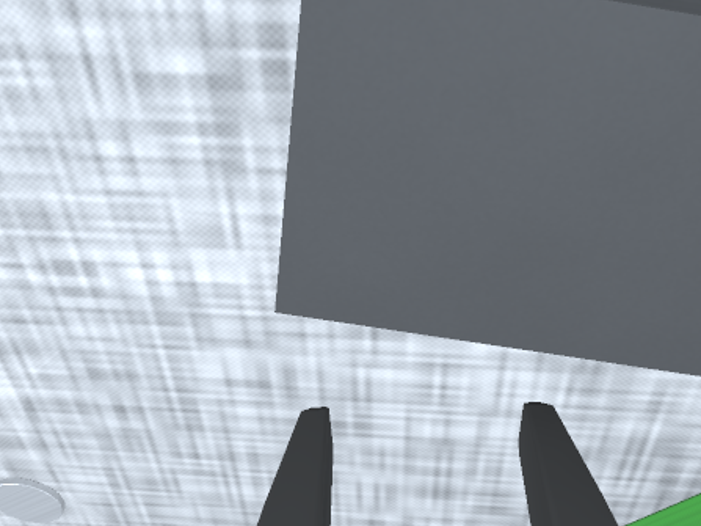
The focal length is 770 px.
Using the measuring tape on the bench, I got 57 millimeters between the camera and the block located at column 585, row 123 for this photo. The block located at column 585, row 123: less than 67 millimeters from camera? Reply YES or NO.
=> YES
